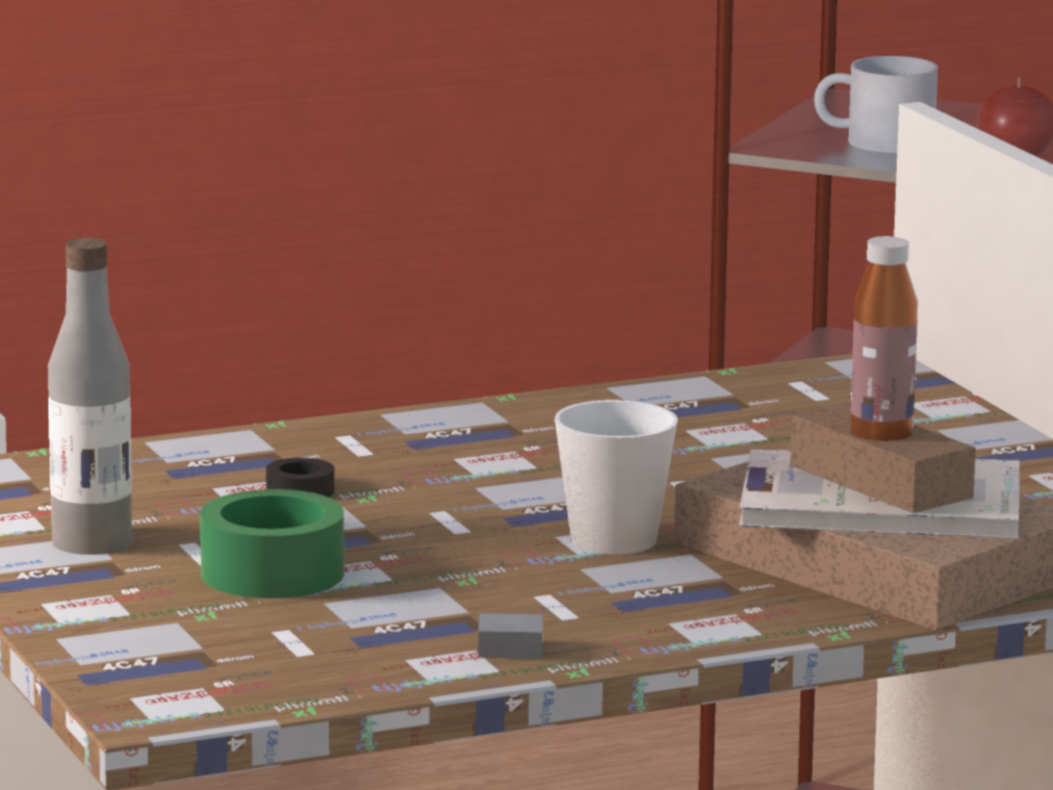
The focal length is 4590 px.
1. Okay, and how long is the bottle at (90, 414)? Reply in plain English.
The true length of the bottle at (90, 414), not its pixel size, is 0.24 m.
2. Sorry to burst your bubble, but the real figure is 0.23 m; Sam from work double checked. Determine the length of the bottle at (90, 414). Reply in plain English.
The true length of the bottle at (90, 414), not its pixel size, is 0.23 m.
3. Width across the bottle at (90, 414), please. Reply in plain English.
The width of the bottle at (90, 414) is 0.06 m.
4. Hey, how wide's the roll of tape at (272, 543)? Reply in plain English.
The roll of tape at (272, 543) has a width of 0.1 m.
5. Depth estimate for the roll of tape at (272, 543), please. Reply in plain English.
The roll of tape at (272, 543) is at a depth of 3.21 m.
